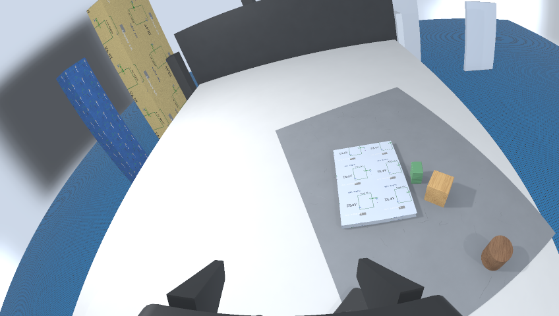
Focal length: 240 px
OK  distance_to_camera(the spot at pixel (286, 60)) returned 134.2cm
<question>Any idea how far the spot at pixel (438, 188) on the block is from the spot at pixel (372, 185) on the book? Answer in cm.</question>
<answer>15.4</answer>
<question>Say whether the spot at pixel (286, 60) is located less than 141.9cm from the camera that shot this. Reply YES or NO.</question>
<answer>YES</answer>
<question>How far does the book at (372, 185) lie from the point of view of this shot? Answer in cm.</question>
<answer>52.2</answer>
